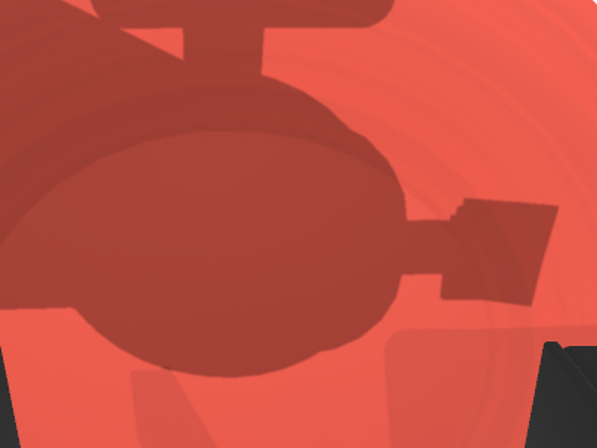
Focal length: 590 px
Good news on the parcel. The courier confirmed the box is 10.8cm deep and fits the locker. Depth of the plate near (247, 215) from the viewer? 13.5cm.
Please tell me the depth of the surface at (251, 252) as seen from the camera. 13.8cm.
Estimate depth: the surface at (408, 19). 11cm.
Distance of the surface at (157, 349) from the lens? 14.7cm.
